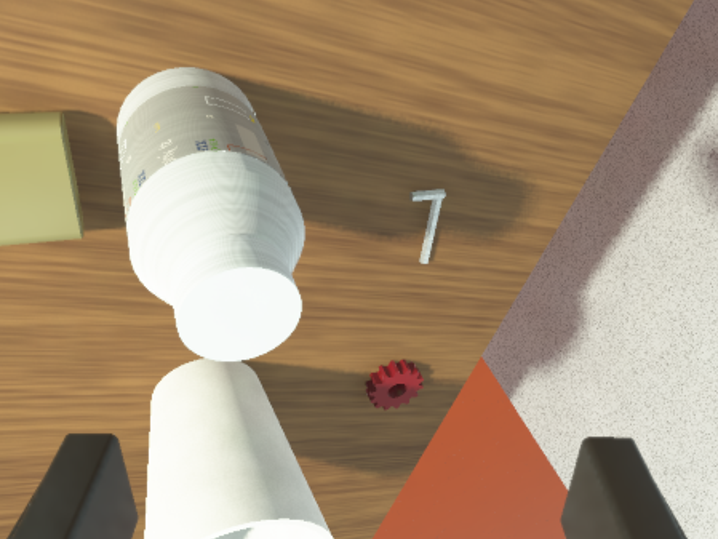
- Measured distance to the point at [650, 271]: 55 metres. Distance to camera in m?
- That 55 metres doesn't fit this picture. I'd estimate 0.568 metres.
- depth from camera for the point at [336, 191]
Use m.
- 0.259 metres
